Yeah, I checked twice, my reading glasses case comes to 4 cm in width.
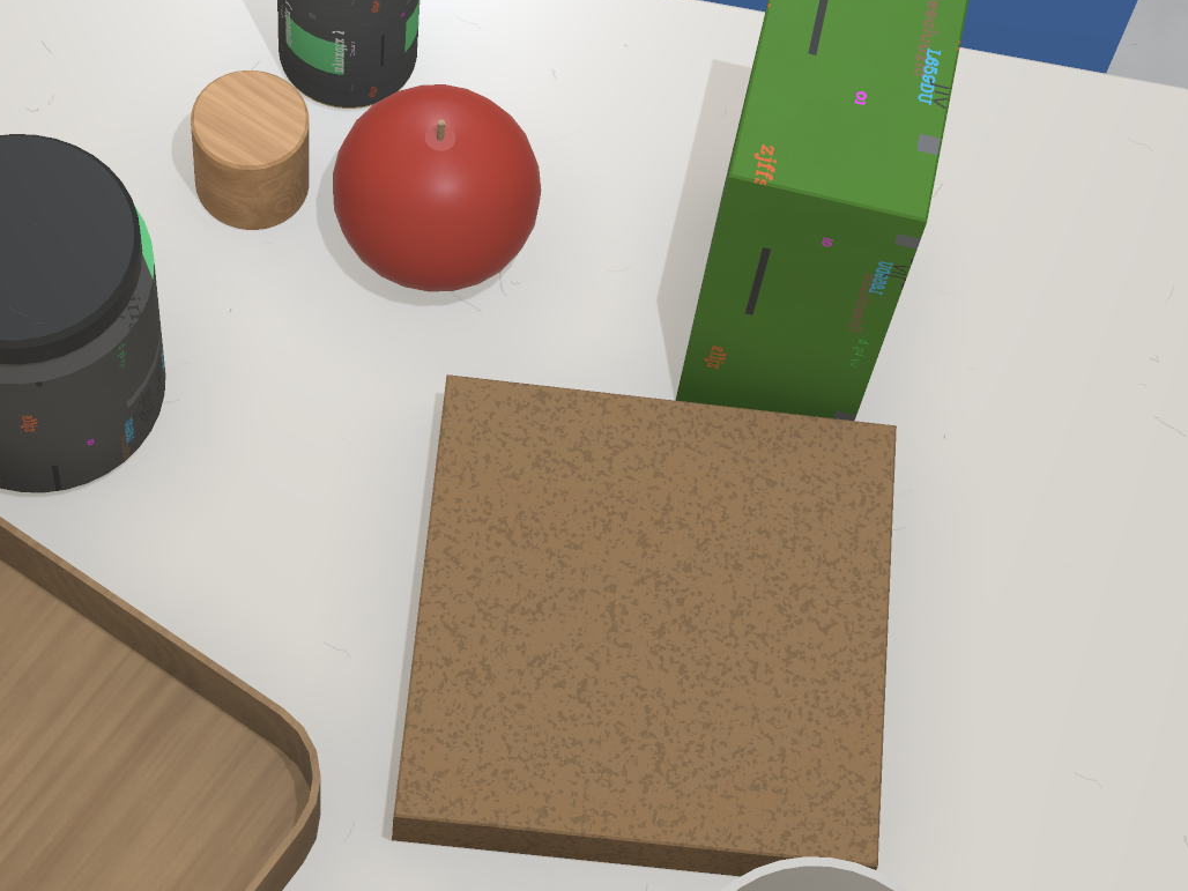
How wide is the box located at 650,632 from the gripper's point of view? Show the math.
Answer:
Depth ≈ 101.9 cm
Endpoints: (418, 607), (885, 656)
Size in the image = √((885 − 418)² + (656 − 607)²) = 470 px
Focal length ≈ 2950 px
Actual size = depth × size in the image ÷ focal length = 101.9 × 470 ÷ 2950 = 16.2 cm
